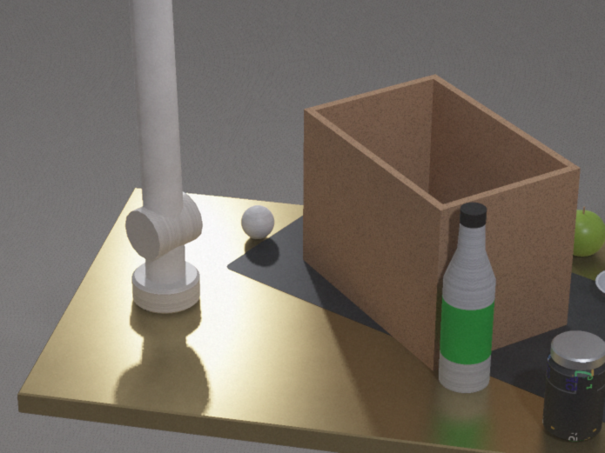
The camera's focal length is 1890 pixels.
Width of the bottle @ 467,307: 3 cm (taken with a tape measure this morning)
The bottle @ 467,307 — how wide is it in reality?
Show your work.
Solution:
Actual span = 3.0 cm (from the question)
No estimate is needed, so the answer is 3.0 cm.
